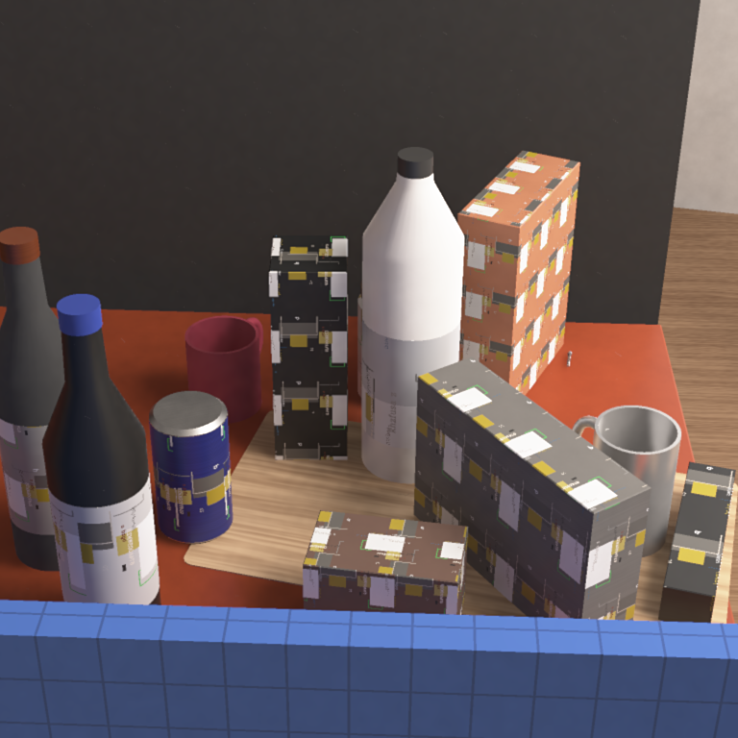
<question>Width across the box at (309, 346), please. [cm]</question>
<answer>It measures about 6.7 cm.</answer>
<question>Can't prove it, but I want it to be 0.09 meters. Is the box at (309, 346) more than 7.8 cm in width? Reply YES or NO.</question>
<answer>NO</answer>
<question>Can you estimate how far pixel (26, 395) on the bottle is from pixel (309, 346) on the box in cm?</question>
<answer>Around 27.4 cm, point to point.</answer>
